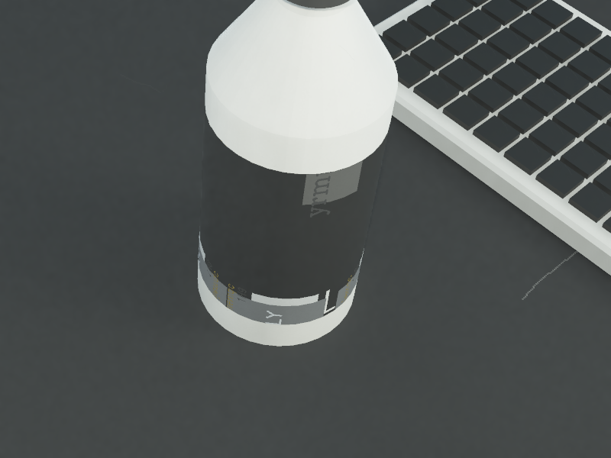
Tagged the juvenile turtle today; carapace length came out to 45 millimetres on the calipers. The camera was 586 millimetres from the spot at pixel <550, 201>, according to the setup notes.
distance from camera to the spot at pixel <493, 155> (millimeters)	604
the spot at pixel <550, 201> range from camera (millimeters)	586
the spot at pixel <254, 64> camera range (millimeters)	428
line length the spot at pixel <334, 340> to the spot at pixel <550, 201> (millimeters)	137
